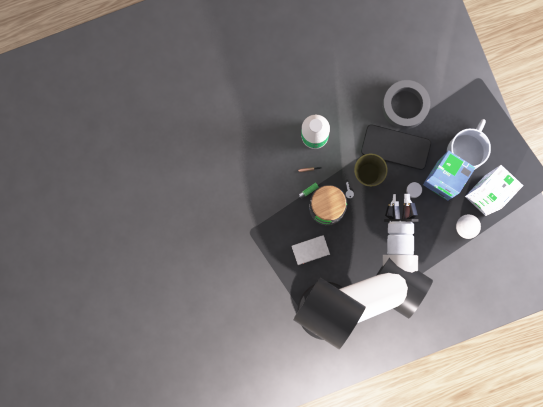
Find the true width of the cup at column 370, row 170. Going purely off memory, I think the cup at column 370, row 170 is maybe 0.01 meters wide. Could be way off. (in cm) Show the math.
Depth ≈ 262.1 cm
Edge pixels: (354, 170), (387, 170)
Size in pixels = 387 - 354 = 33 px
Focal length ≈ 1110 px
Actual size = depth * size in pixels / focal length = 262.1 * 33 / 1110 = 7.8 cm
